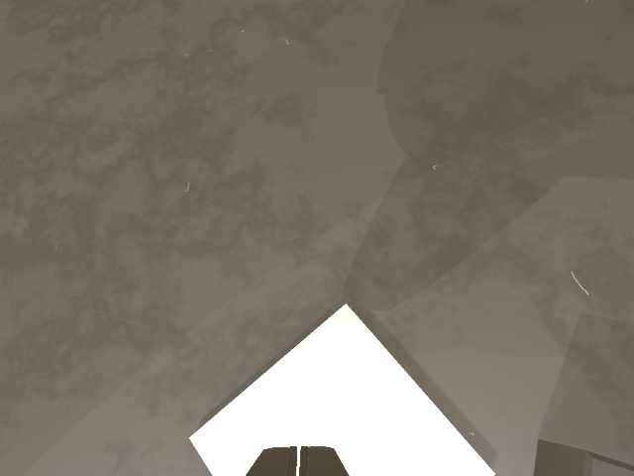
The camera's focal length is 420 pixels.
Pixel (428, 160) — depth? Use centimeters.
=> I'd estimate 19.3 centimeters.
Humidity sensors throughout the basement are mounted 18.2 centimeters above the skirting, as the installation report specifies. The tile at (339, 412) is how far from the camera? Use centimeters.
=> I'd say 15.5 centimeters.
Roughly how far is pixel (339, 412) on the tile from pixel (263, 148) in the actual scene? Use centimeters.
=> Close to 12.3 centimeters.
